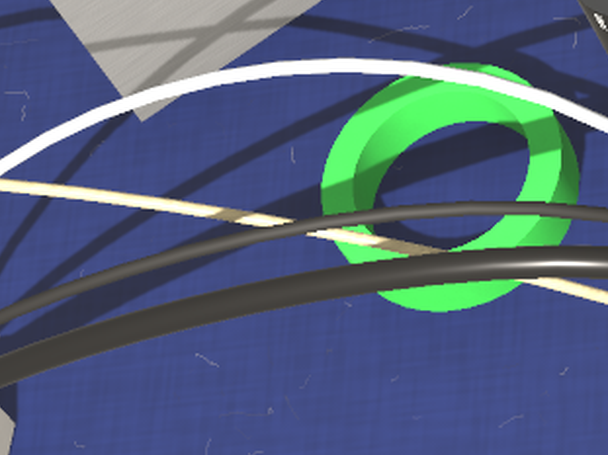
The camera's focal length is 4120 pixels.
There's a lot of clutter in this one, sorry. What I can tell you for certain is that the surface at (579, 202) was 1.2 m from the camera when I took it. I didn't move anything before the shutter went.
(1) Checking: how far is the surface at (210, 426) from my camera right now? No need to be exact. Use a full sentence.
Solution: In camera coordinates, the surface at (210, 426) has a depth of 1.2 m.
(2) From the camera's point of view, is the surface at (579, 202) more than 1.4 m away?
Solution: No
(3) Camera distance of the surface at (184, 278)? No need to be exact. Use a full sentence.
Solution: The camera is separated from the surface at (184, 278) by 1.2 m.
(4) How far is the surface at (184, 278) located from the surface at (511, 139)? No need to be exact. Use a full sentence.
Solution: Measured point to point, the surface at (184, 278) and the surface at (511, 139) are 0.1 m apart.
